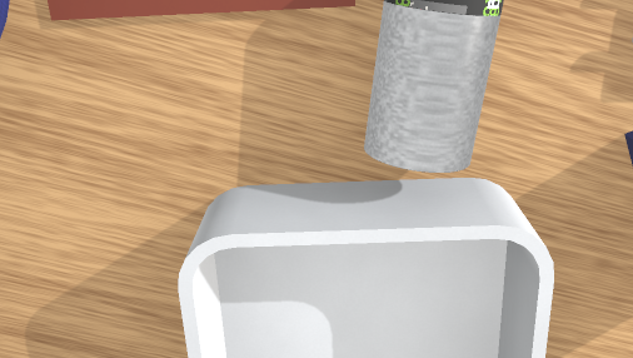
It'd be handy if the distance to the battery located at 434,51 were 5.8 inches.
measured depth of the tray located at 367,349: 9.6 inches.
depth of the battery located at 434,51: 6.9 inches.
